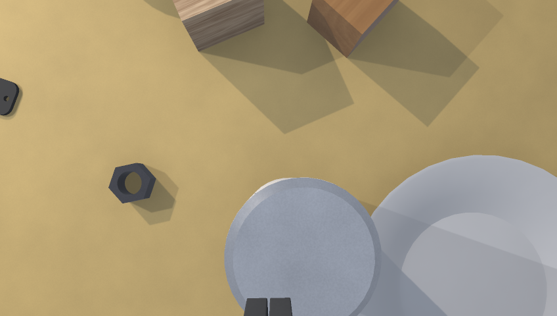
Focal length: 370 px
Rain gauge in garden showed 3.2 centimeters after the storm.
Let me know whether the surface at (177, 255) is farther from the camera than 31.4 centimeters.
No
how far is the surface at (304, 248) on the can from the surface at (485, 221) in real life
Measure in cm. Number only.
18.7
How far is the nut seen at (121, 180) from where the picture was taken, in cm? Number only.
26.2
